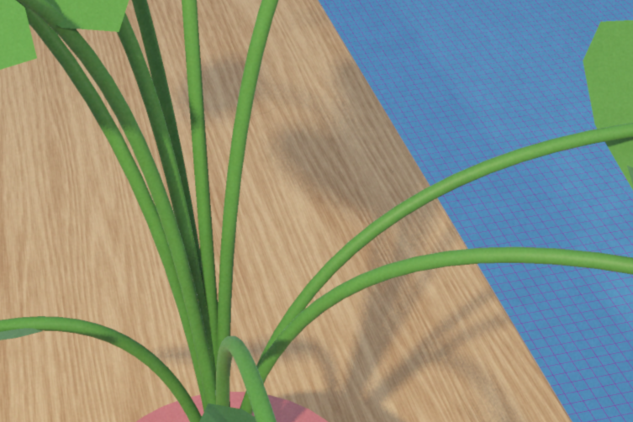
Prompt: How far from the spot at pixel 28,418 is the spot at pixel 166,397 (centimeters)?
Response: Approximately 6.2 centimetres

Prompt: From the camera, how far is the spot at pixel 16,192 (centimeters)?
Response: Approximately 67.2 centimetres

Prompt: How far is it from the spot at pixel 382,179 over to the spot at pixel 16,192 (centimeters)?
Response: Approximately 21 centimetres

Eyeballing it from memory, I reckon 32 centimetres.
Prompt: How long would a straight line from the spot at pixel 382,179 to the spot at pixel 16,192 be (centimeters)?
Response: Approximately 21 centimetres

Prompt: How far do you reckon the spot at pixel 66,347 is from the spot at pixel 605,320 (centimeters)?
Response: Approximately 126.3 centimetres

